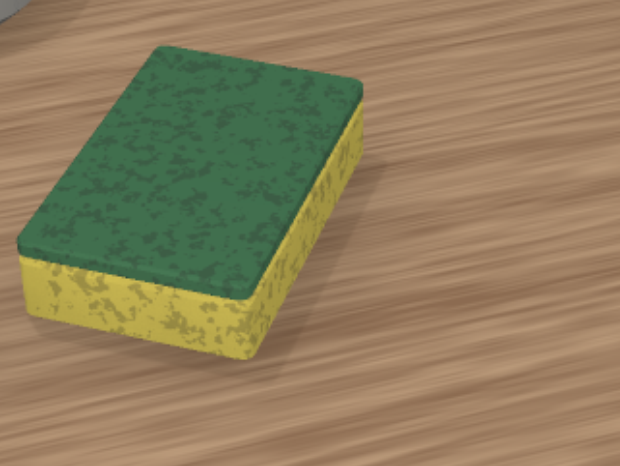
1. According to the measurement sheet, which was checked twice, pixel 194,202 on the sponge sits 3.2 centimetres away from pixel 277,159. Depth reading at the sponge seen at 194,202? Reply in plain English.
The camera sees the sponge seen at 194,202 at a depth of 58.6 centimetres.
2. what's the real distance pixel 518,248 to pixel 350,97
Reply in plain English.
A straight line from pixel 518,248 to pixel 350,97 would be 7.2 centimetres long.
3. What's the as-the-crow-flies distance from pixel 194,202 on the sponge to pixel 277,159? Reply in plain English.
The Euclidean distance from pixel 194,202 on the sponge to pixel 277,159 measures 3.2 centimetres.
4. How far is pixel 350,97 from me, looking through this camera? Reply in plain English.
Along the camera's viewing axis, pixel 350,97 is 62.8 centimetres out.
